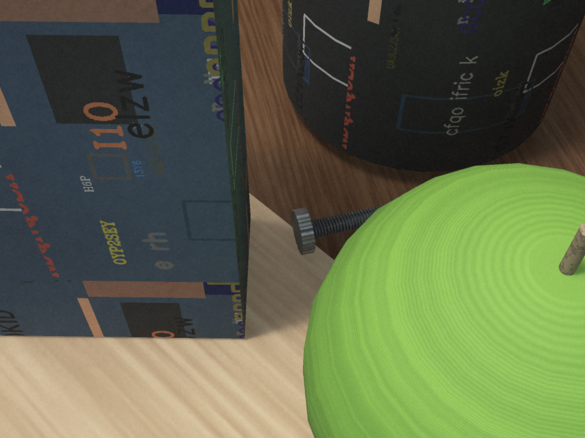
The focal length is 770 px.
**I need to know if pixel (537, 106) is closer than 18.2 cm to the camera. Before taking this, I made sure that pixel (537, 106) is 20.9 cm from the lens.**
No.

